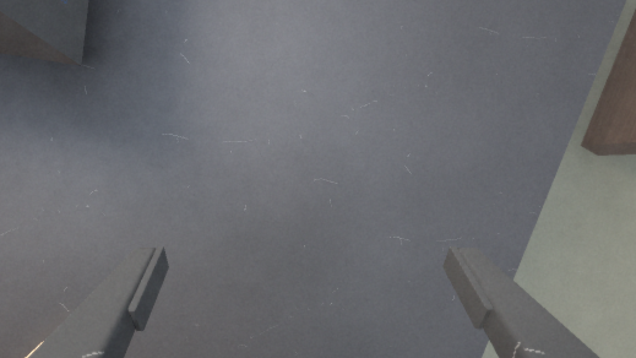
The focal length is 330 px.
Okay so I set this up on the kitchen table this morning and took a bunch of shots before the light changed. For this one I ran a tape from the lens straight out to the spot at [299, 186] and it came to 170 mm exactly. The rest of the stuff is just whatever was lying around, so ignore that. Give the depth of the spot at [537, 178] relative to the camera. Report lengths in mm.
206 mm.

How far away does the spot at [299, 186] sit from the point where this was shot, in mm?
170 mm.

